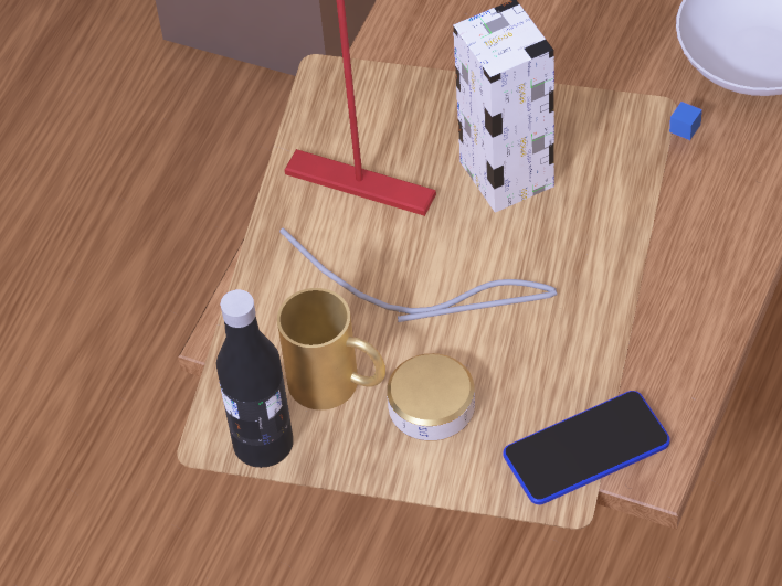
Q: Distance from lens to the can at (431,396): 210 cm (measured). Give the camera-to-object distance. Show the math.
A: Depth = 210.0 cm (given)
Answer: 210.0 cm
